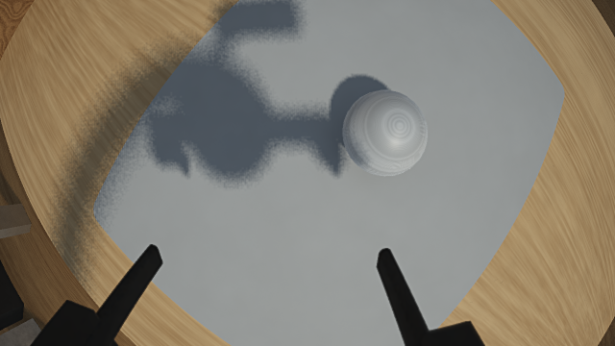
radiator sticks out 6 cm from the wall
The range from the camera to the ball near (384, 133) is 13 cm.
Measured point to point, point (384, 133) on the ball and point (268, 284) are 14 cm apart.
